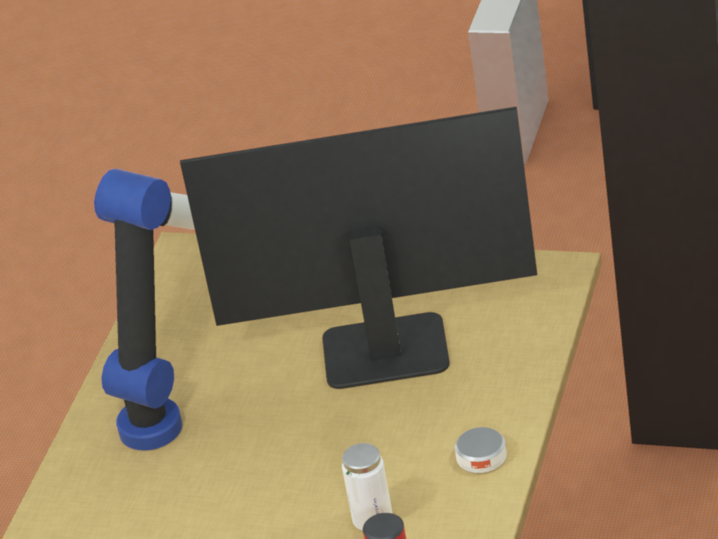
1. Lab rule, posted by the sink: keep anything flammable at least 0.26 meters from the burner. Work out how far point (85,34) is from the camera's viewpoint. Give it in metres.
approx. 7.4 meters
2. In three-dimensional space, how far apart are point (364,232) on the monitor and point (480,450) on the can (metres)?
approx. 0.4 meters
